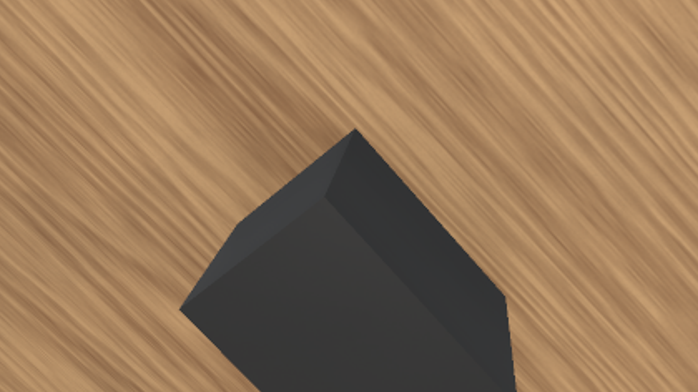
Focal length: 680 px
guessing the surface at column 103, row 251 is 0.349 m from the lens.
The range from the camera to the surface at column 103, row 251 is 0.184 m.
